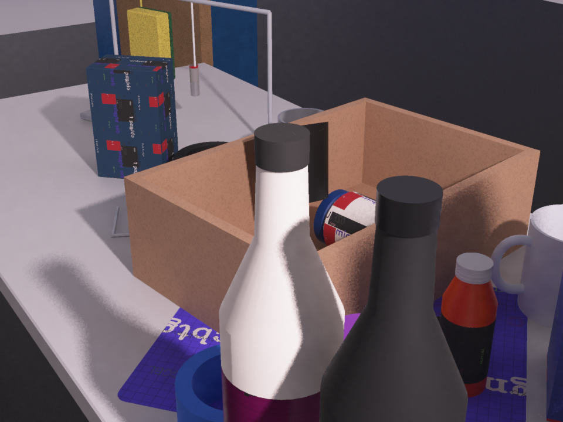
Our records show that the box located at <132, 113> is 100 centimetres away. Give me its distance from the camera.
100 centimetres

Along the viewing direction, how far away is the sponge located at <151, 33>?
115.8 centimetres

